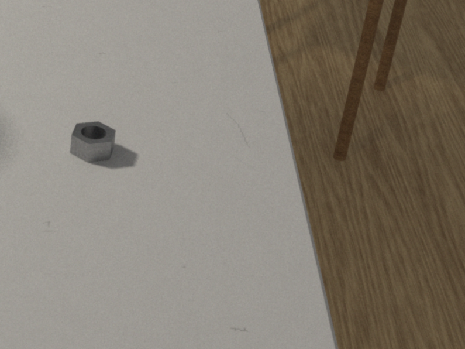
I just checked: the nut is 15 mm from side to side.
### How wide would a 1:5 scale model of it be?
3 mm

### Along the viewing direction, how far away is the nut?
388 mm

